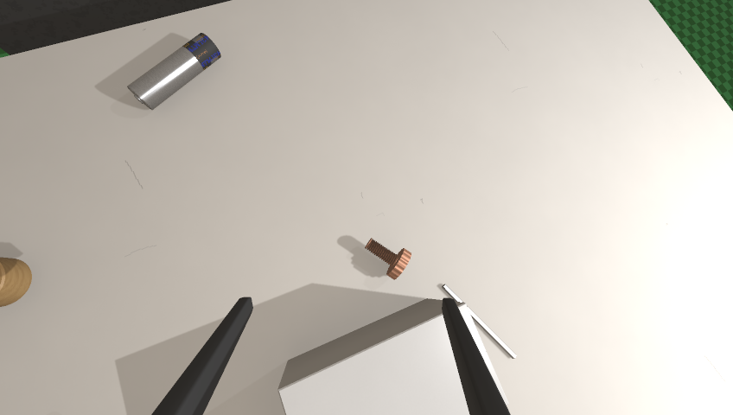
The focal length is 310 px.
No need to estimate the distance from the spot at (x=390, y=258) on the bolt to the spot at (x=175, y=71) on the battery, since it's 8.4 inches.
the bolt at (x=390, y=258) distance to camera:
9 inches.
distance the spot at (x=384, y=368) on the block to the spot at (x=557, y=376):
6.6 inches.
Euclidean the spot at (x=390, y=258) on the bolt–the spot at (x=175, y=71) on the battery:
8.4 inches.
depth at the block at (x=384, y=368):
6.4 inches.
